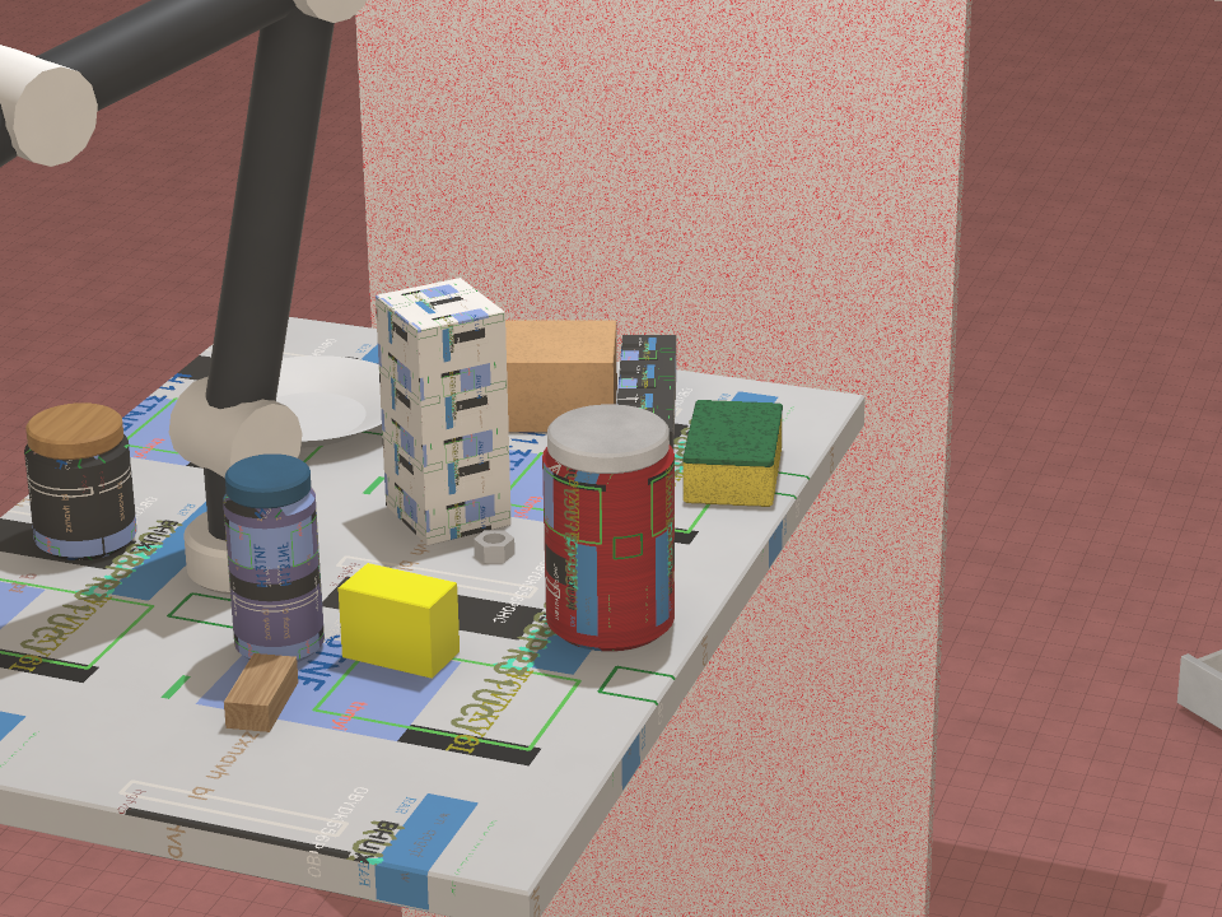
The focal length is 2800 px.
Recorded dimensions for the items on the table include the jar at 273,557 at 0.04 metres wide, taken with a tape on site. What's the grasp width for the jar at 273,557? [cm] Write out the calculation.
Actual size ≈ 4.0 cm (from the question)
So the width is 4.0 cm.
